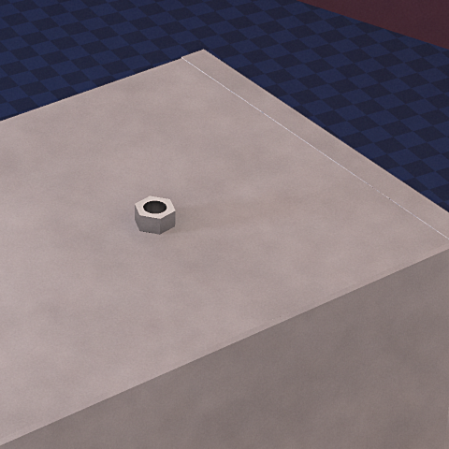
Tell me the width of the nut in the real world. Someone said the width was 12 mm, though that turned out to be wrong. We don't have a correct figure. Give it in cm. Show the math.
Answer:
Depth ≈ 108.6 cm
Edge pixels: (135, 213), (174, 216)
Apparent size = √((174 - 135)² + (216 - 213)²) = 39 px
Focal length ≈ 2080 px
Real size = depth · apparent size / focal length = 108.6 · 39 / 2080 = 2.0 cm
